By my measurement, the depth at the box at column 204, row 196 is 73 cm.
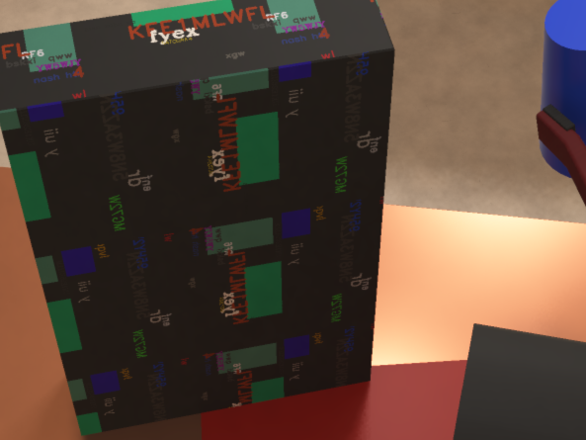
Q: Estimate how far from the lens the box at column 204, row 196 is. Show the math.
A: Distance ≈ 73.0 cm (given)
No estimate is needed, so the answer is 73.0 cm.
